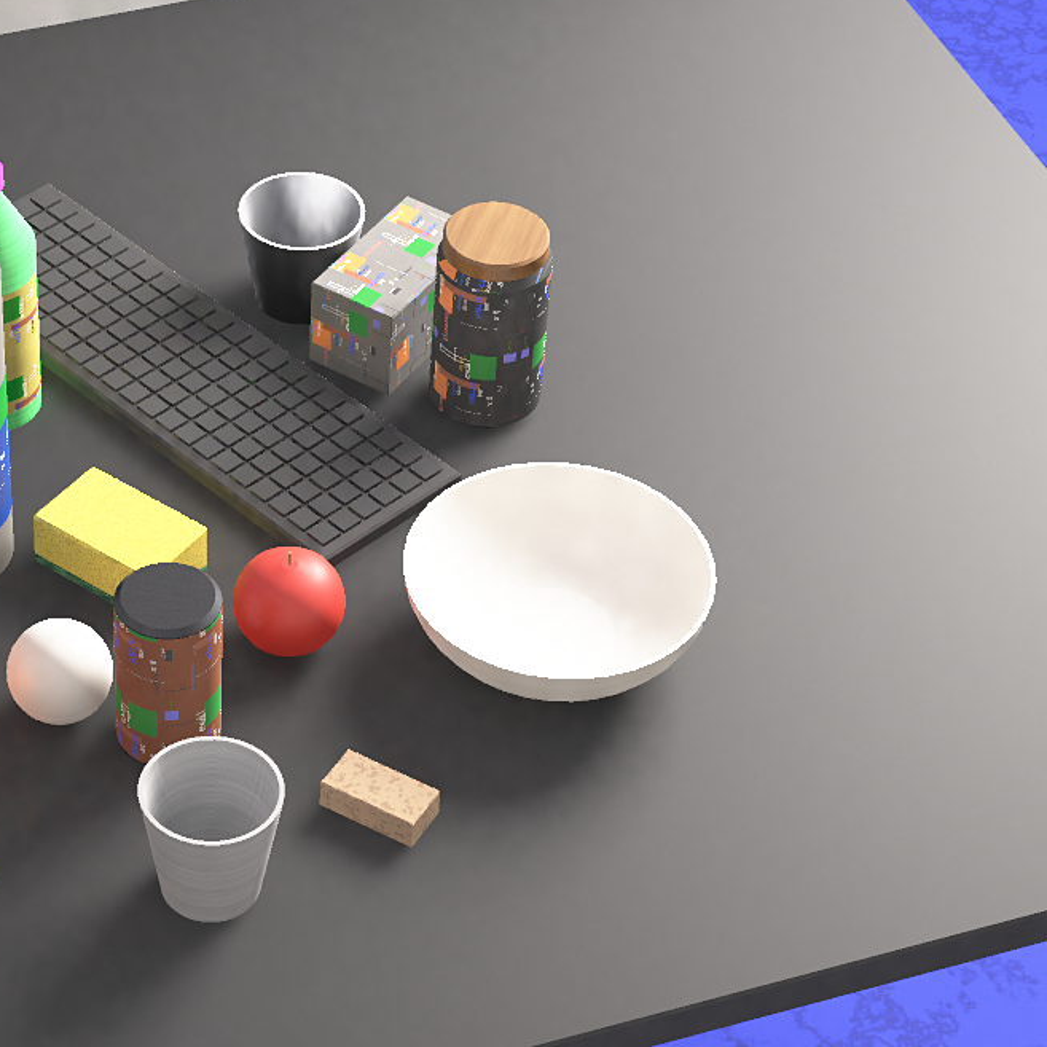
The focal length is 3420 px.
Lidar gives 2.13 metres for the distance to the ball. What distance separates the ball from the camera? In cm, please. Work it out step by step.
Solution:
Depth = 213.0 cm (as stated)
So the depth is 213.0 cm.
